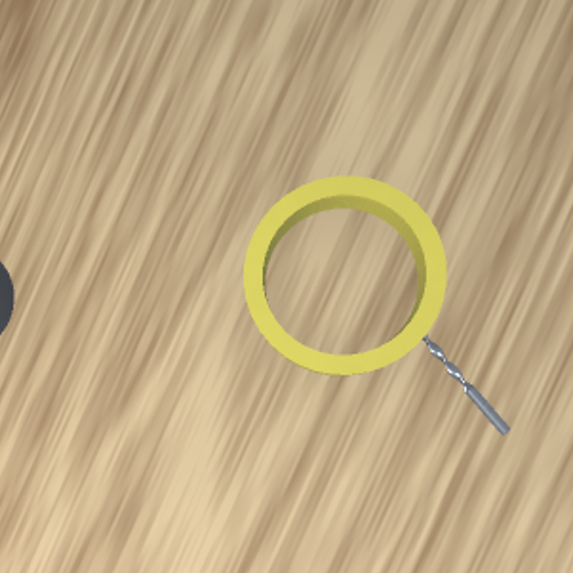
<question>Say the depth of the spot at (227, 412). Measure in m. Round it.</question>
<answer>It's 0.35 m away.</answer>
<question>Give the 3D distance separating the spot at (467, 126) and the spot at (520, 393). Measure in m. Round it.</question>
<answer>They're about 0.13 m apart.</answer>
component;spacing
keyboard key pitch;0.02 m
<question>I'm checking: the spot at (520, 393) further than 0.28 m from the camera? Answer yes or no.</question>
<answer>yes</answer>
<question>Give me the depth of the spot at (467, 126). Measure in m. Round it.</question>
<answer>The depth is 0.37 m.</answer>
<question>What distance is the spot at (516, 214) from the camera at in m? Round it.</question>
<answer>It's about 0.36 m away.</answer>
